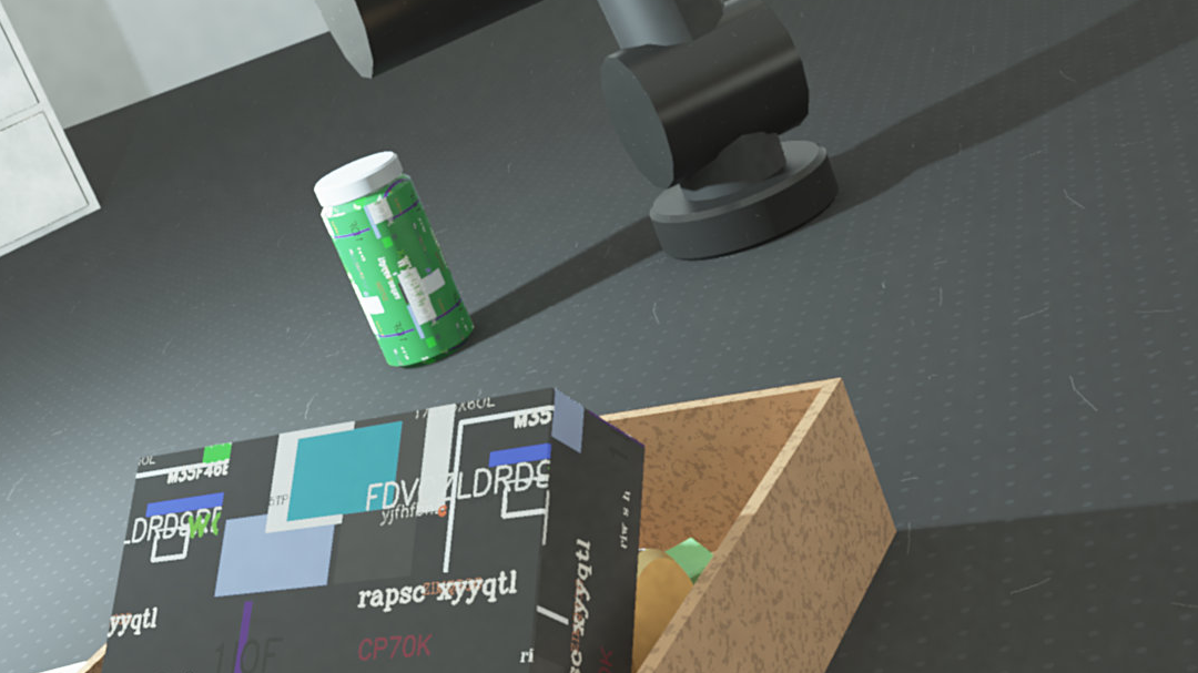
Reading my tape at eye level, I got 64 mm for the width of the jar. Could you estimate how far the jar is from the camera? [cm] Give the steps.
True size = 6.4 cm, as given
Opposite edges: (352, 280), (438, 243)
Apparent size = sqrt((438 - 352)^2 + (280 - 243)^2) = 94 px
Focal length: about 1750 px
Distance = focal length * true size / apparent size = 1750 * 6.4 / 94 = 119.1 cm
